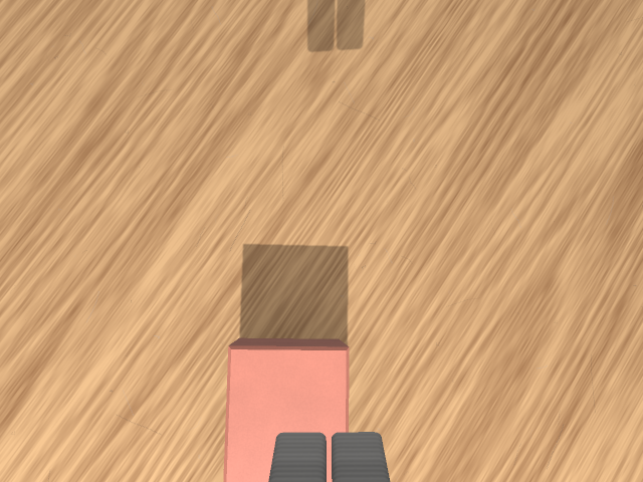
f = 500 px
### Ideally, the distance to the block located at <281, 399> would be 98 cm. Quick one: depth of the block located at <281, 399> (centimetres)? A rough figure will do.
20 cm

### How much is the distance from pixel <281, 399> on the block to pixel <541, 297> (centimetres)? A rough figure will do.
15 cm

